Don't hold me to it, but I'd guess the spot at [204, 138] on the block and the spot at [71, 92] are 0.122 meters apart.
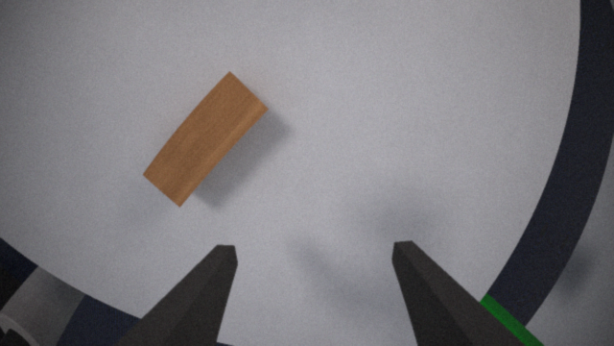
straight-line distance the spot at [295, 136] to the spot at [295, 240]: 0.071 meters
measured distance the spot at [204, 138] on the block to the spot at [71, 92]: 0.108 meters
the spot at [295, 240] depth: 0.172 meters
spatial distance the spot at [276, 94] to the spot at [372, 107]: 0.062 meters
